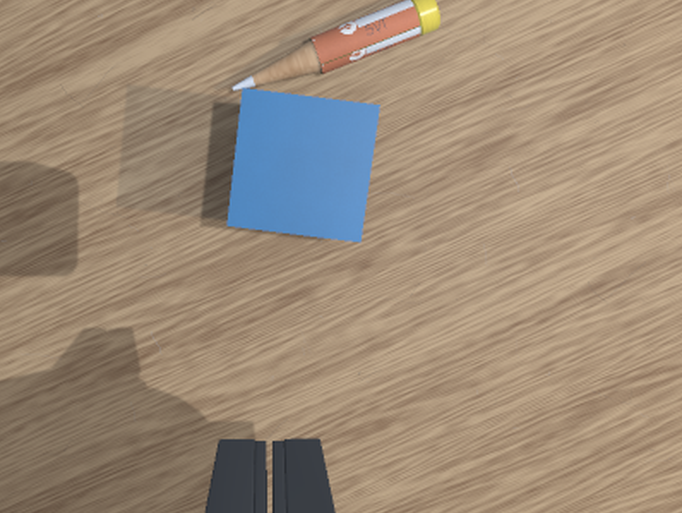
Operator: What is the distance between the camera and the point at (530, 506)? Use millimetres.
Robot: Roughly 324 mm
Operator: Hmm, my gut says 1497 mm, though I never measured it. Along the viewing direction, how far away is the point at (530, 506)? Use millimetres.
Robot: Roughly 324 mm
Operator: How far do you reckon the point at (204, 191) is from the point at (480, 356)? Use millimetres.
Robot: Roughly 145 mm
